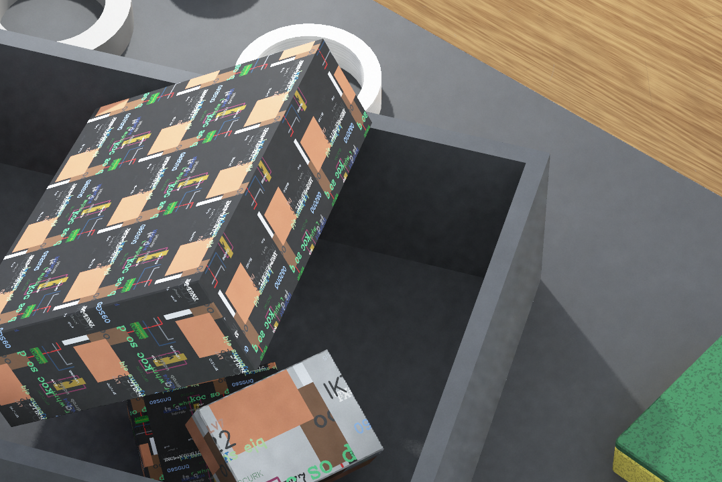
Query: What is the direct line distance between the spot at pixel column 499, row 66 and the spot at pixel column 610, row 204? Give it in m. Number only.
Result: 0.68
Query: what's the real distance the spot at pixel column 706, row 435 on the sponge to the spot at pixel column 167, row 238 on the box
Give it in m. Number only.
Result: 0.35
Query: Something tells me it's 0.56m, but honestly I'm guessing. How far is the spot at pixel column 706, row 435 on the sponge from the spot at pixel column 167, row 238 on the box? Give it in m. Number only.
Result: 0.35
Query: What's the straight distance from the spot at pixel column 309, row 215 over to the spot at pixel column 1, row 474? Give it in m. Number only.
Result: 0.22
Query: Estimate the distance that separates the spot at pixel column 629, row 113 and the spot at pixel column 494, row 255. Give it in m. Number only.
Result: 0.79
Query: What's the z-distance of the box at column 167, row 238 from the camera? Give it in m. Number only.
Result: 1.33
